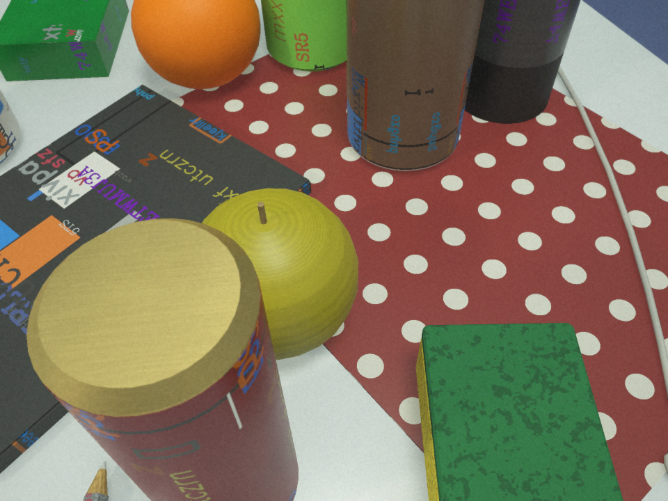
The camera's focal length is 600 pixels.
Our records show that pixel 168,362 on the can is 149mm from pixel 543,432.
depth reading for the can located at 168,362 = 128mm.
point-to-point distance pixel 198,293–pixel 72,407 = 36mm.
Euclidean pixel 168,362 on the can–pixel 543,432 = 149mm.
